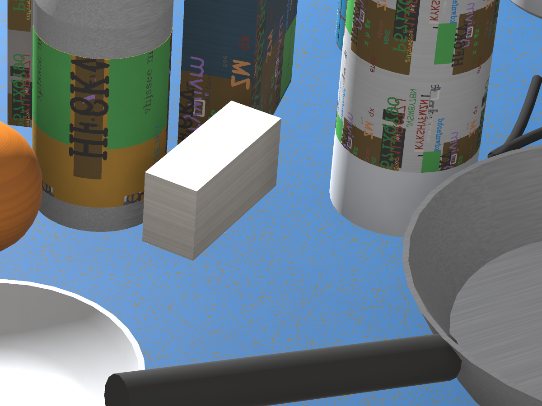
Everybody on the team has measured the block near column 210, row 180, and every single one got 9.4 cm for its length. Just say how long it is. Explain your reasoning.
Actual size = 9.4 cm (given)
Answer: 9.4 cm
